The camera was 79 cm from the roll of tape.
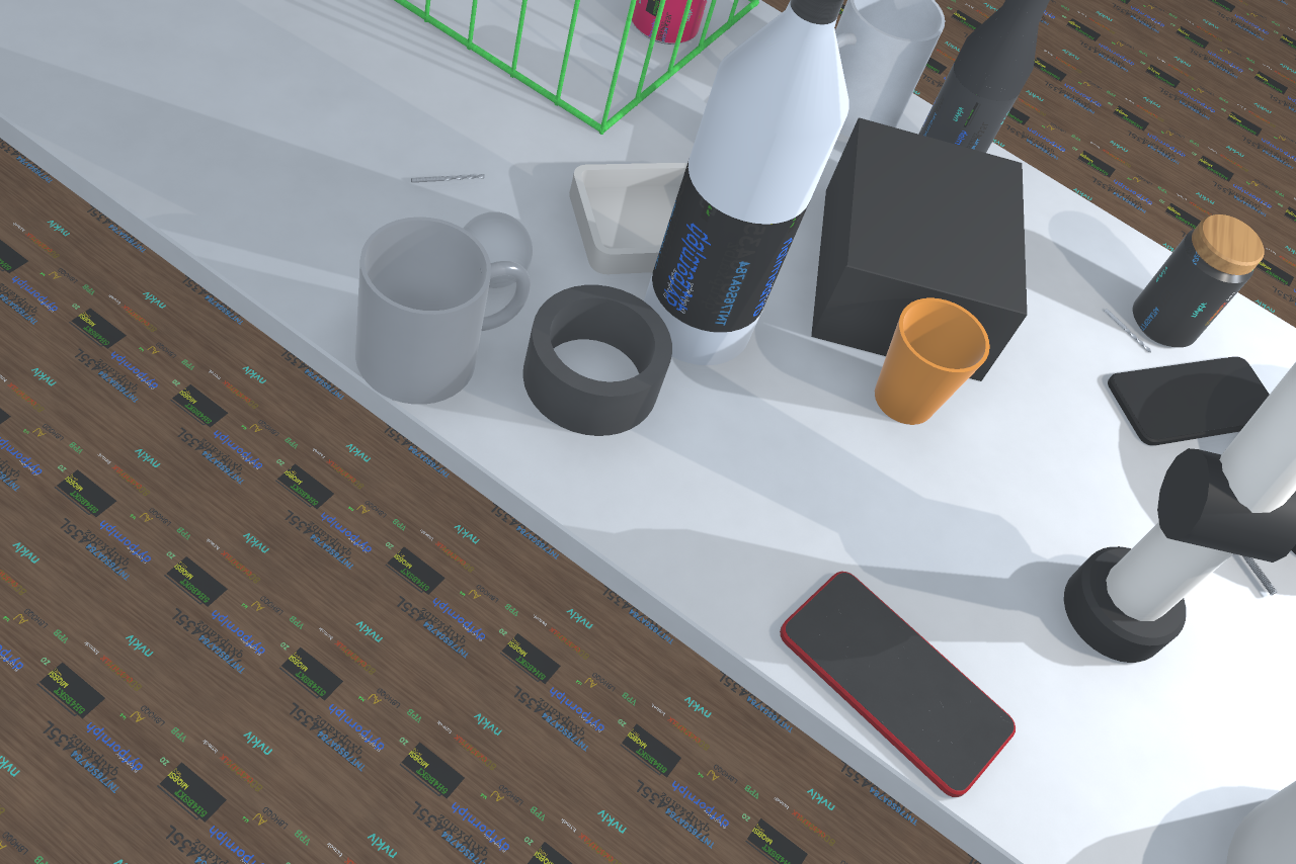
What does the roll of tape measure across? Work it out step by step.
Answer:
Depth = 79.0 cm (given)
Edge pixels: (529, 343), (663, 377)
Size in the image = √((663 − 529)² + (377 − 343)²) = 138 px
Focal length ≈ 1310 px
Actual size = depth × size in the image ÷ focal length = 79.0 × 138 ÷ 1310 = 8.3 cm
